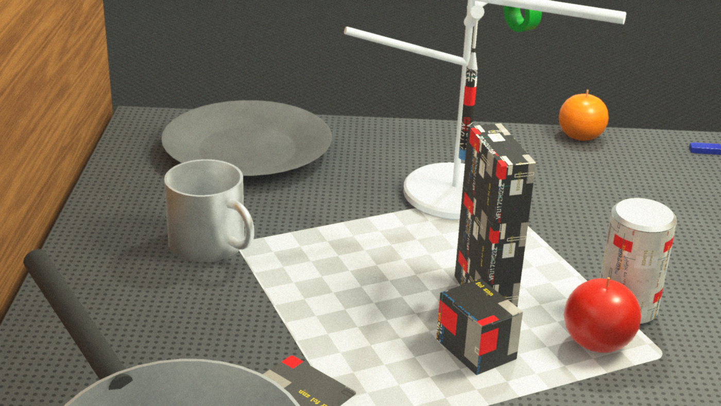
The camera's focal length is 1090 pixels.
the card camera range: 104.8 cm
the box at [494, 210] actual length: 16.3 cm
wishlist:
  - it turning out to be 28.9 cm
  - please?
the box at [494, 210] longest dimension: 16.3 cm
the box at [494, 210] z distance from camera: 108.1 cm
